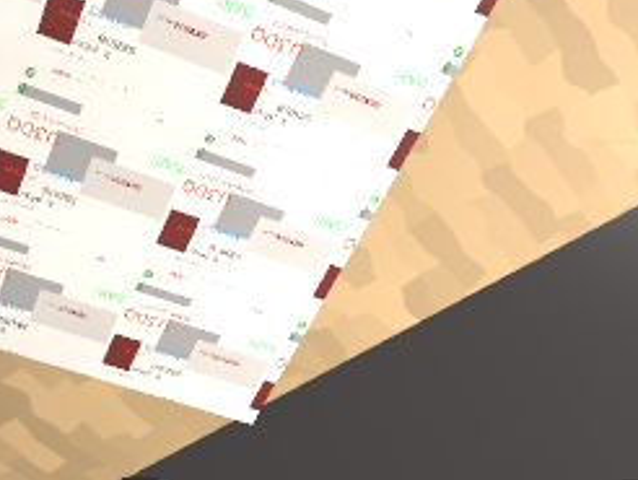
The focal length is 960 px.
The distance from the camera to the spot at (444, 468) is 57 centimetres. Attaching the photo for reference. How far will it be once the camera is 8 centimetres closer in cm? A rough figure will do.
49 centimetres
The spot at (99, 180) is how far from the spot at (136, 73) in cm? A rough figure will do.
approximately 6 centimetres
